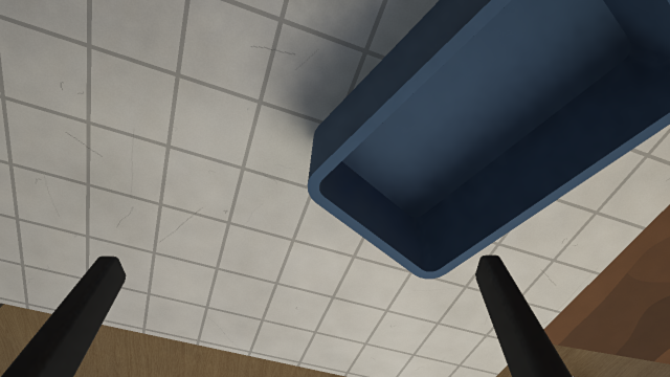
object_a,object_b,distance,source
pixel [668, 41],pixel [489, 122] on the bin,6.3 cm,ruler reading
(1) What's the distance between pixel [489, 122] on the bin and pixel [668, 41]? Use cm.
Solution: 6.3 cm
